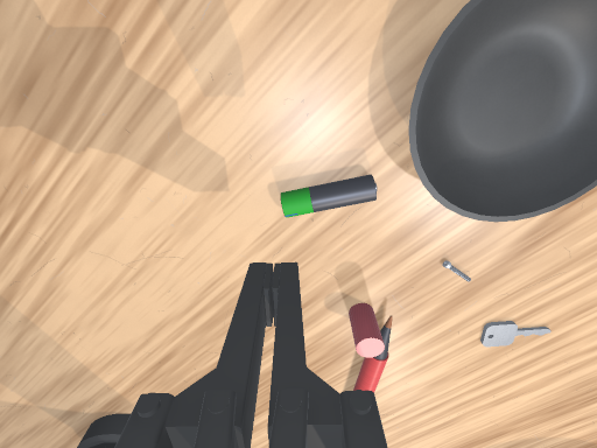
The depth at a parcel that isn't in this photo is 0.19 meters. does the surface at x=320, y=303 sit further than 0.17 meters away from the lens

Yes

